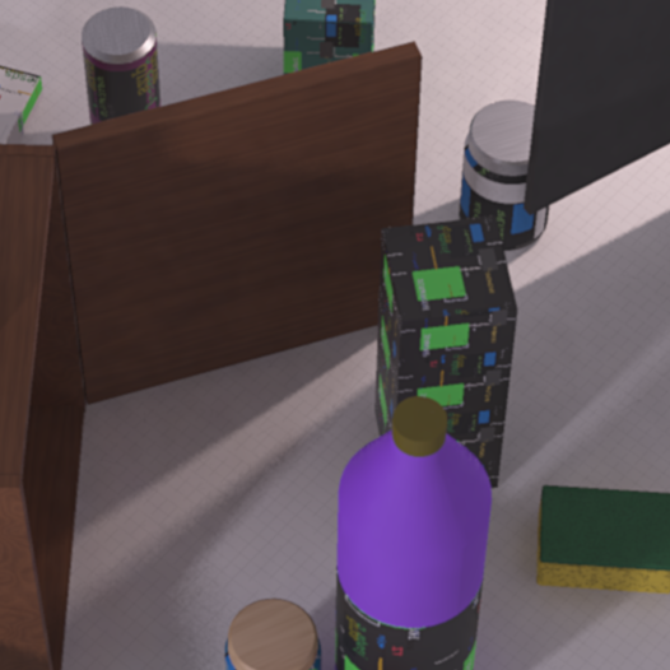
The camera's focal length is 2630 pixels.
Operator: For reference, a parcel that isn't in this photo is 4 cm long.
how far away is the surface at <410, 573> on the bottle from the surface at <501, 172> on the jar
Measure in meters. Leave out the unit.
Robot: 0.42
